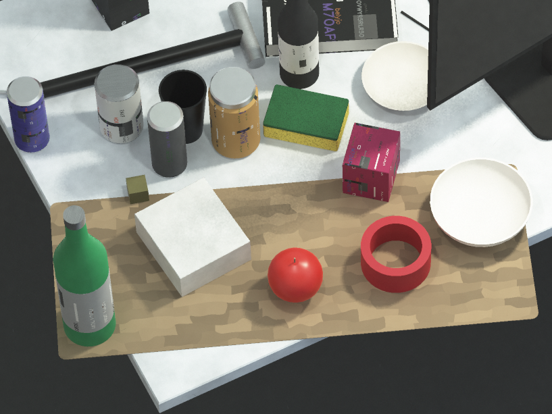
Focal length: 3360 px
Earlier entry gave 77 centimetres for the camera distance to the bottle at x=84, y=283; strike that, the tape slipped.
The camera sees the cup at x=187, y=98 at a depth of 501 centimetres.
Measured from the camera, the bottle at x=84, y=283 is 469 centimetres away.
